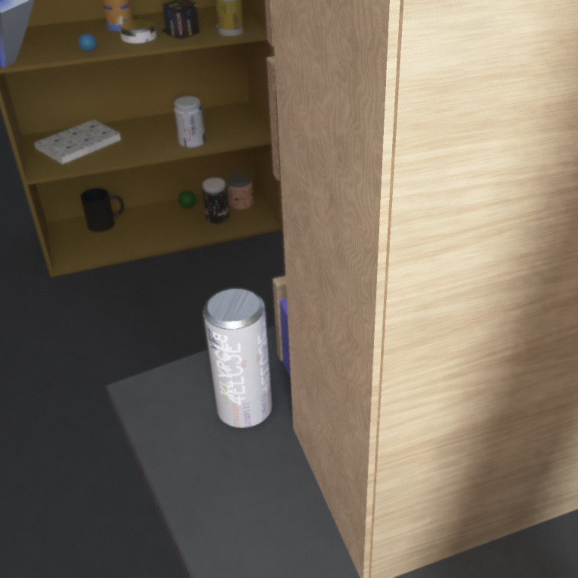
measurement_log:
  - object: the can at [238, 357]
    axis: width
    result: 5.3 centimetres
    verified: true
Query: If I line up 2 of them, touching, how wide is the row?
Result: 10.6 centimetres.
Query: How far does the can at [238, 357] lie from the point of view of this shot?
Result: 68.4 centimetres.
